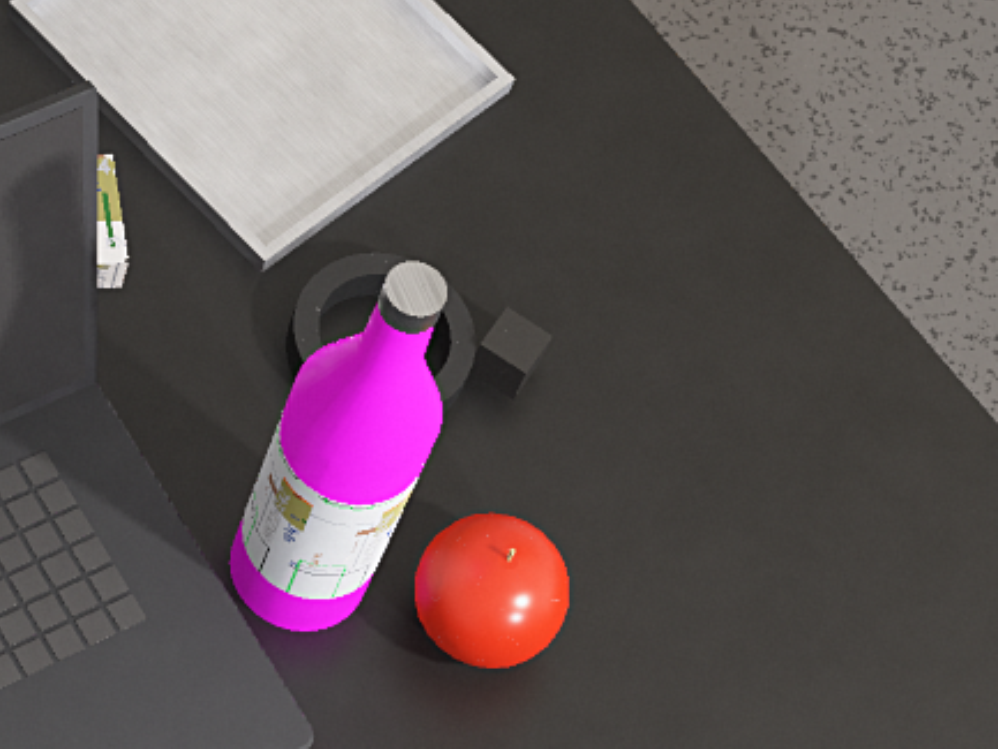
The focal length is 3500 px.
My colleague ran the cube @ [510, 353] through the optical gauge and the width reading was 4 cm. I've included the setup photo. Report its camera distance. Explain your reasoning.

Real span = 4.0 cm (as stated)
Opposite edges: (485, 336), (533, 368)
Span in the image = sqrt((533 - 485)^2 + (368 - 336)^2) = 58 px
Distance from the camera = focal length * real span / span in the image = 3500 * 4.0 / 58 = 241.4 cm
